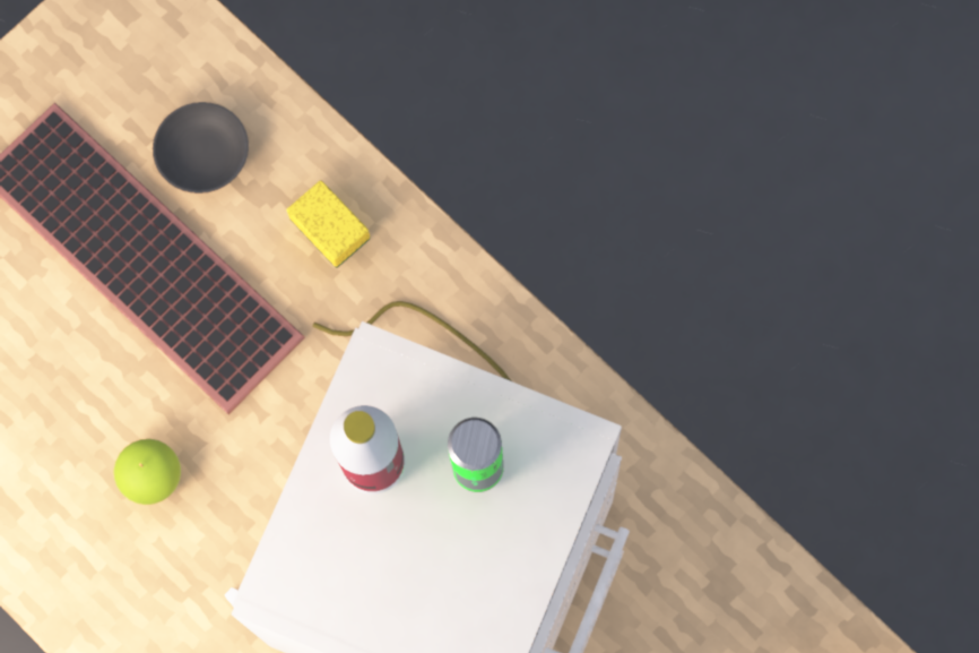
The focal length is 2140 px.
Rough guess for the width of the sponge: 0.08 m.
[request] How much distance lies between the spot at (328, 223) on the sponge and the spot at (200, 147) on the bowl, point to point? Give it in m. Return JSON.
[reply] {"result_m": 0.2}
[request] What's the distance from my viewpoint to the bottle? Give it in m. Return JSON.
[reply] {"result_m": 2.06}
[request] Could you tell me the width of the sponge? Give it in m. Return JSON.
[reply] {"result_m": 0.06}
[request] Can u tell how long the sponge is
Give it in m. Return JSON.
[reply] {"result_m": 0.09}
